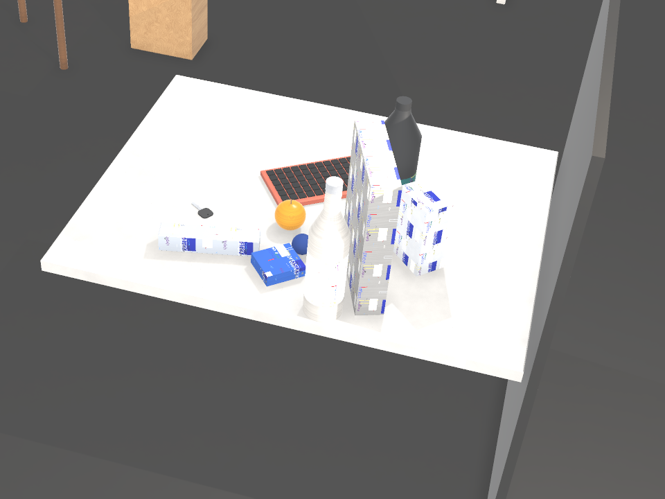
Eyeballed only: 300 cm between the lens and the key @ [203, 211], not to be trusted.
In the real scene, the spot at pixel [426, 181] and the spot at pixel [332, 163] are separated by 34 cm, point to point.
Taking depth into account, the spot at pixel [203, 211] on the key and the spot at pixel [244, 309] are 30 cm apart.
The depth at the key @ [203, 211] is 223 cm.
